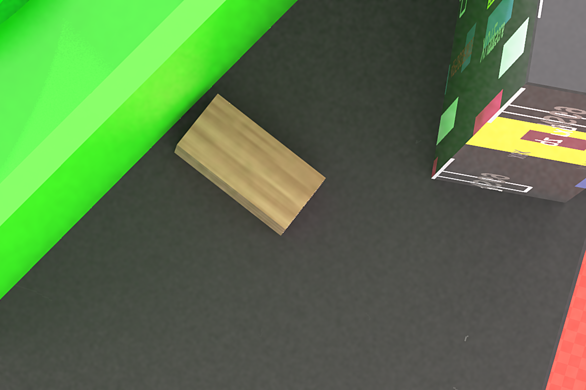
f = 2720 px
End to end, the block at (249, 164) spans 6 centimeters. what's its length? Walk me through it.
True span: about 6.0 cm, as given
There's nothing to calculate: the length is 6.0 cm.
